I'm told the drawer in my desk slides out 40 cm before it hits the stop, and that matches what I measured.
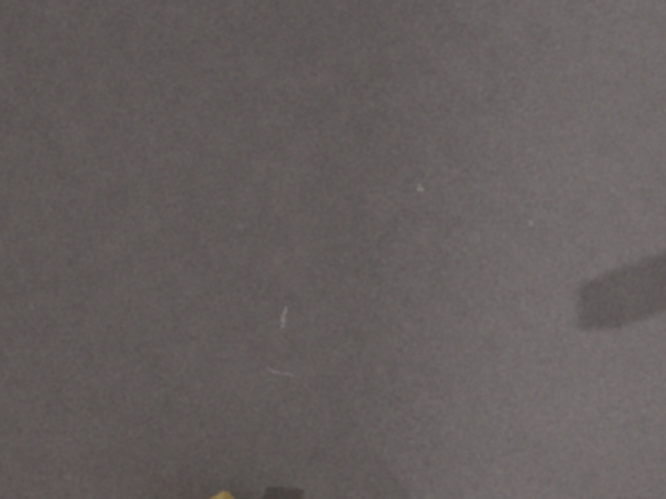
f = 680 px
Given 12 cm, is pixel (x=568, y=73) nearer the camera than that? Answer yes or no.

no

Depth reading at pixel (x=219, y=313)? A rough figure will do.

23 cm

